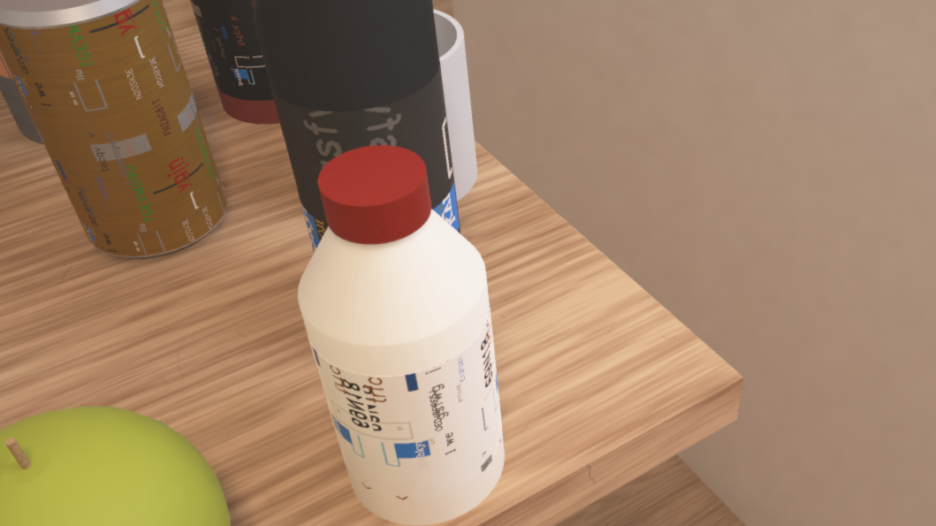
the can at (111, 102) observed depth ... 378 mm.
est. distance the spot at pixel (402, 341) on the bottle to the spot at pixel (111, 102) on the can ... 204 mm.
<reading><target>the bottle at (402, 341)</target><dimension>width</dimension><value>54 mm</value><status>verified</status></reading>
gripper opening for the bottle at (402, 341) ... 54 mm.
